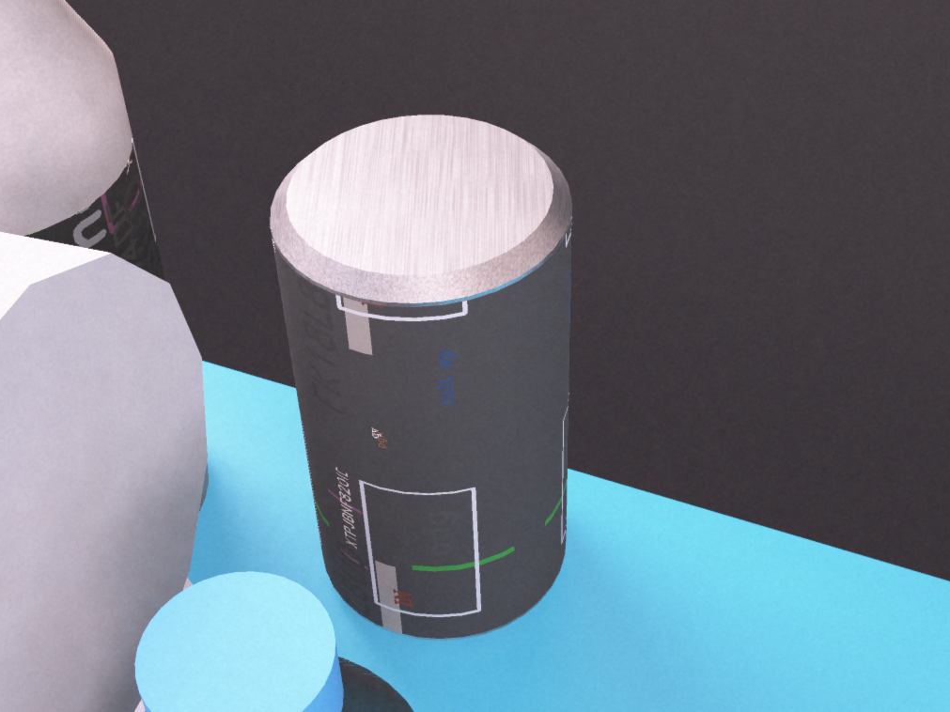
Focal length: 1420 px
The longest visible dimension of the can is 5.2 inches.
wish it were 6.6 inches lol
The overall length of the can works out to 5.2 inches.
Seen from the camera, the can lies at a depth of 11.7 inches.
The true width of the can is 2.5 inches.
